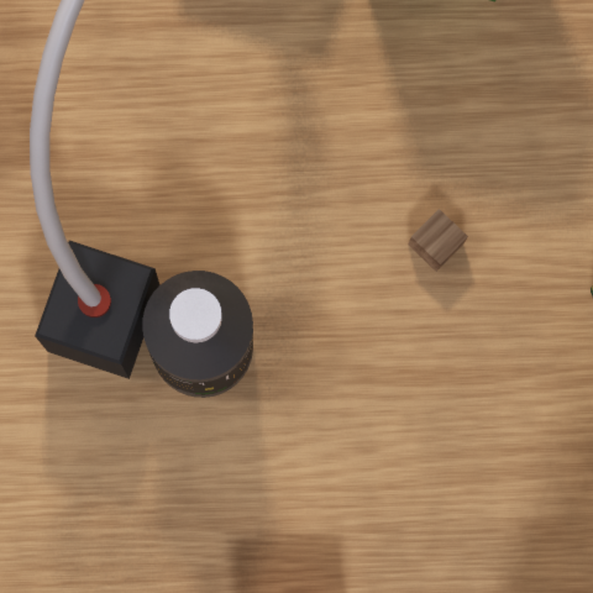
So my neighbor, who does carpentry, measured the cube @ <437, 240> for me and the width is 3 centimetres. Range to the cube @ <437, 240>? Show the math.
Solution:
Real span ≈ 3.0 cm (your figure)
Edges: (421, 256), (454, 223)
Span in pixels = √((454 - 421)² + (256 - 223)²) = 47 px
Focal length ≈ 1820 px
Depth = focal length × real span / span in pixels = 1820 × 3.0 / 47 = 116.2 cm
